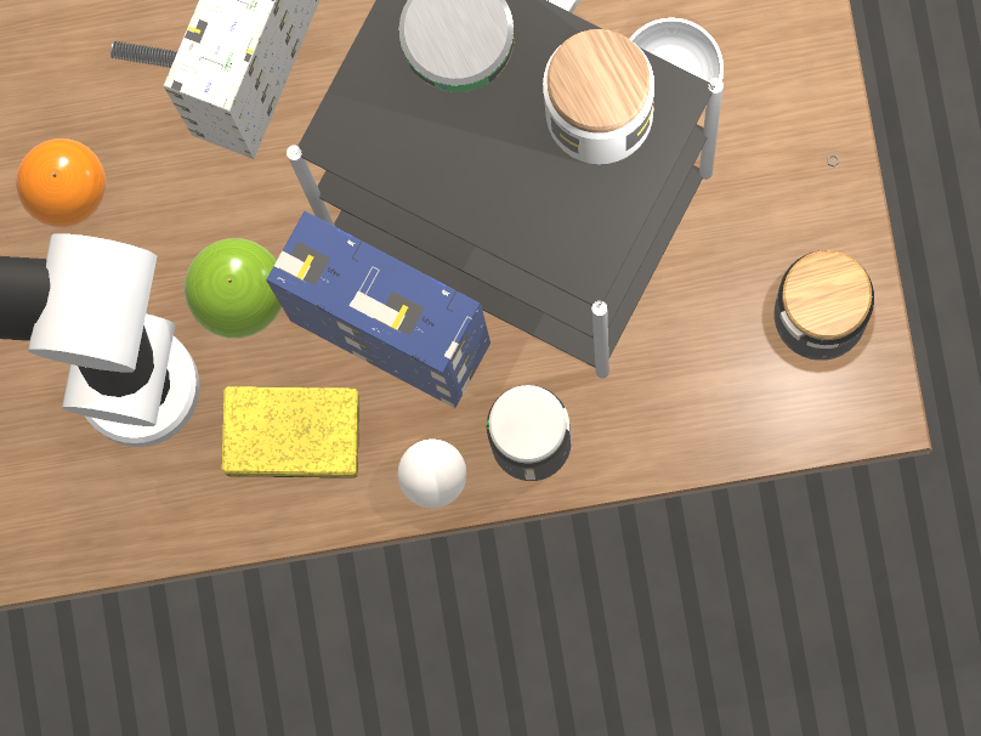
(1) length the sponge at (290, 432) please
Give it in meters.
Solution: I'd put the sponge at (290, 432) at 0.11 m.
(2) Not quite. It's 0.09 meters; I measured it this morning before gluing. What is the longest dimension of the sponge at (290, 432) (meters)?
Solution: It's 0.09 m long.
